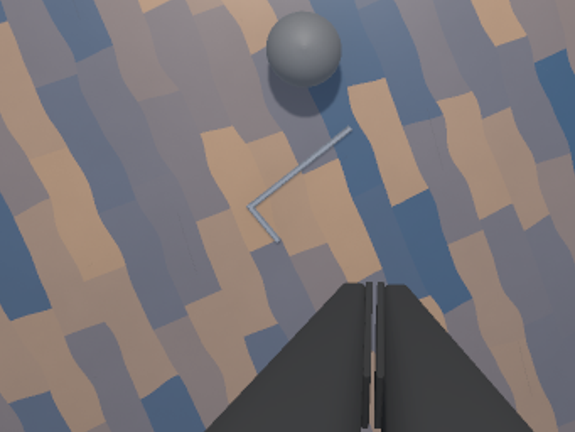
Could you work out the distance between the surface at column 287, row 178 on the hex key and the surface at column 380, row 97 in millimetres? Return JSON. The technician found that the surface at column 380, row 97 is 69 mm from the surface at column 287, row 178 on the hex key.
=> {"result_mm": 69}
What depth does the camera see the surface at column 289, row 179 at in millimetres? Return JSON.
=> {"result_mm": 355}
